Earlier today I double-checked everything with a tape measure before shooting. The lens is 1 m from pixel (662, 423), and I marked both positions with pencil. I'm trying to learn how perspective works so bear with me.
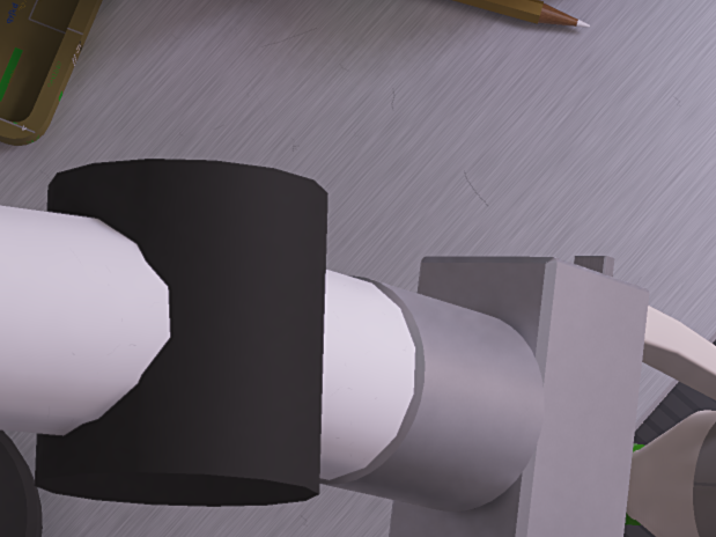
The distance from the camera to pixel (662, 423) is 1 m.
